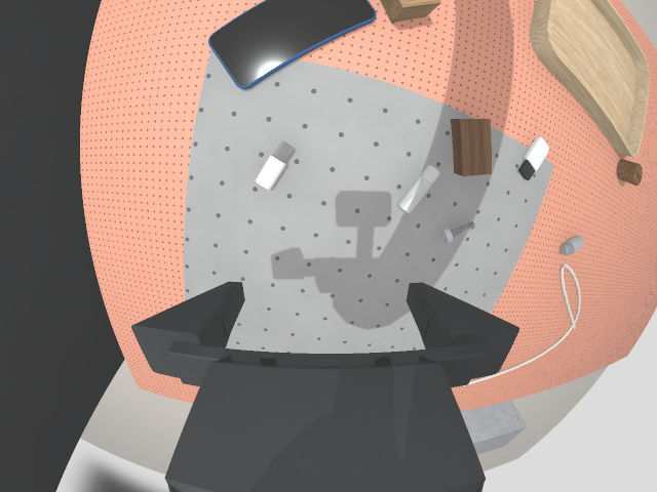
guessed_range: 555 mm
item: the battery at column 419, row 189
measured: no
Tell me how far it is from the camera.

Around 236 mm.

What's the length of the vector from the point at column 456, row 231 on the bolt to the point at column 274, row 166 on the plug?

Around 190 mm.

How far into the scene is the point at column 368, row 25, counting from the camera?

Around 184 mm.

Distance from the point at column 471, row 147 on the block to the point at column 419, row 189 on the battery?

Around 67 mm.

